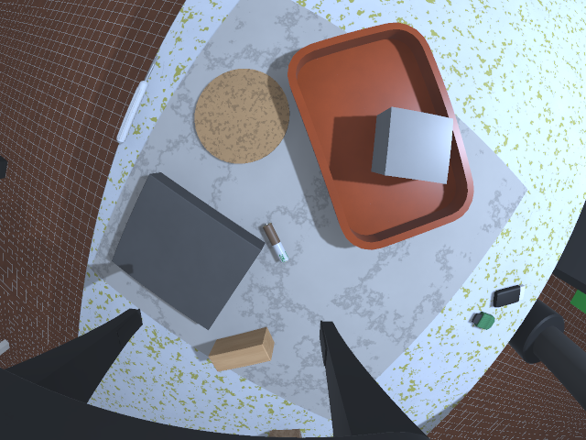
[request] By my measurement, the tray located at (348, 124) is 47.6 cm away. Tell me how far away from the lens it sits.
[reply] 47.6 cm
